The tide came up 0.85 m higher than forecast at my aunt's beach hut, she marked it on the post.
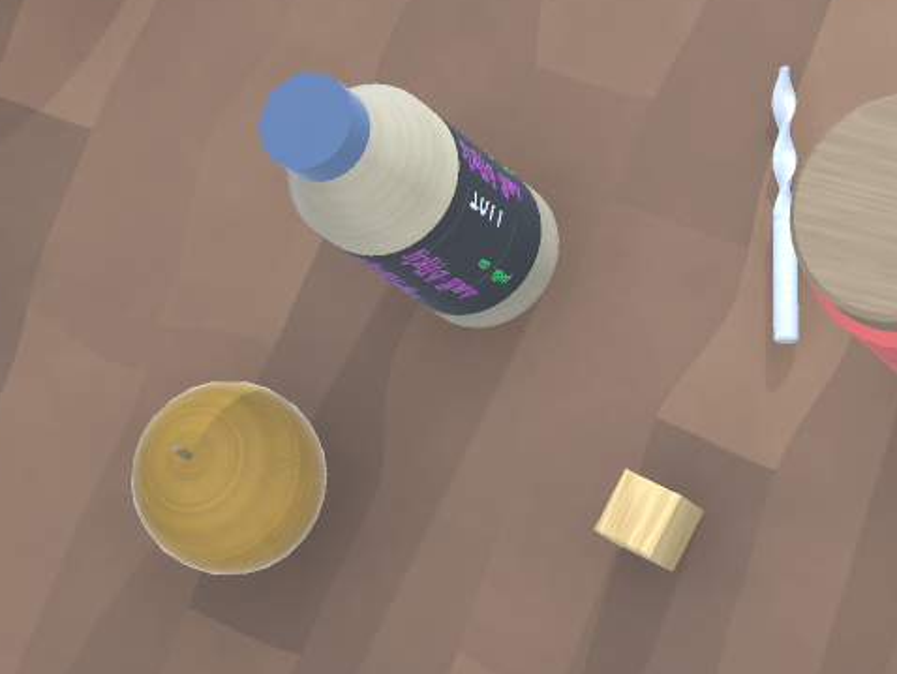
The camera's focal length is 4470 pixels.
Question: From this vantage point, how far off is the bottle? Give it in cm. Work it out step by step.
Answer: Real size ≈ 5.0 cm
Endpoints: (360, 259), (453, 125)
Apparent size = √((453 − 360)² + (259 − 125)²) = 163 px
Depth = focal length × real size ÷ apparent size = 4470 × 5.0 ÷ 163 = 137.1 cm
